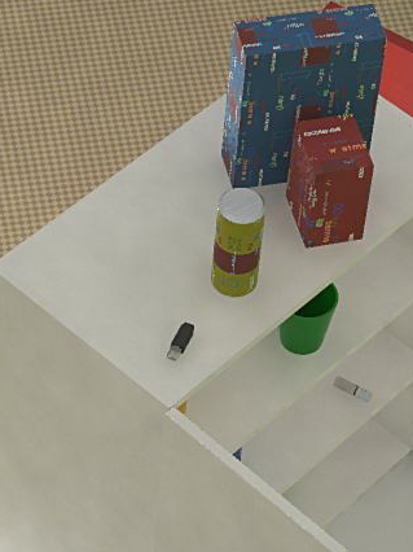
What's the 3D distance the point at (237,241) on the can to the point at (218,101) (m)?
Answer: 0.33 meters
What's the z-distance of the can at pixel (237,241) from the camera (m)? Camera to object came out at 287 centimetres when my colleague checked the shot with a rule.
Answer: 2.87 meters
